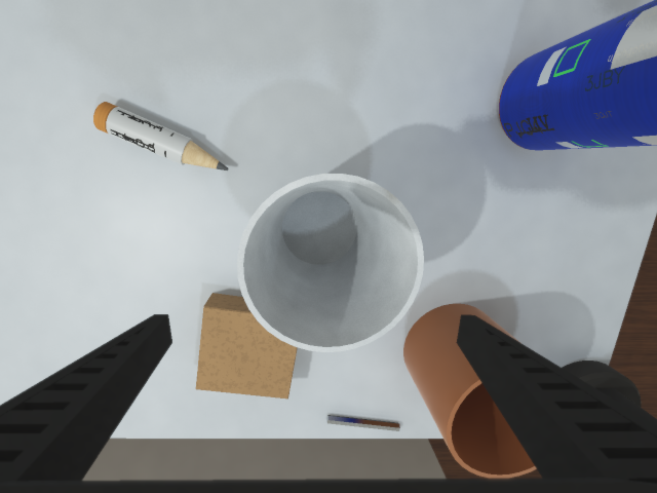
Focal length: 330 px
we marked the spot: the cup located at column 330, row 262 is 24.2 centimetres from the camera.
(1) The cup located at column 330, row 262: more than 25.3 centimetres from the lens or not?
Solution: No.
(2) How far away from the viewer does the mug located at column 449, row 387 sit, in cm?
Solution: 19.8
